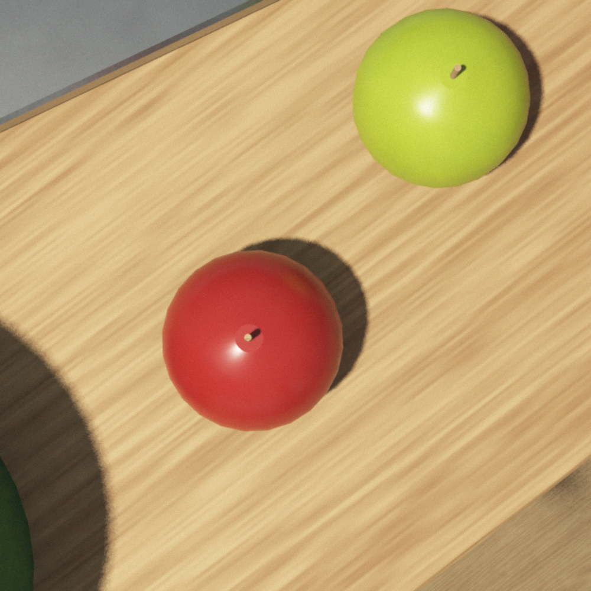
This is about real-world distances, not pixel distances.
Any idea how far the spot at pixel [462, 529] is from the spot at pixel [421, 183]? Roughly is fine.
The Euclidean distance from the spot at pixel [462, 529] to the spot at pixel [421, 183] measures 15 cm.
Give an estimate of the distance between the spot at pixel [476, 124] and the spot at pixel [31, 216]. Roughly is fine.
A straight line from the spot at pixel [476, 124] to the spot at pixel [31, 216] would be 20 cm long.
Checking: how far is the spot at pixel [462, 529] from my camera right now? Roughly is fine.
The z-distance from the camera to the spot at pixel [462, 529] is 42 cm.
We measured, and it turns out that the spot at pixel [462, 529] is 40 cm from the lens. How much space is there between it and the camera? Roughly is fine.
In camera coordinates, the spot at pixel [462, 529] has a depth of 40 cm.
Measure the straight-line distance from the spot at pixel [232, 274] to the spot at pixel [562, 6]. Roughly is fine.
Between the spot at pixel [232, 274] and the spot at pixel [562, 6], the distance is 19 cm.
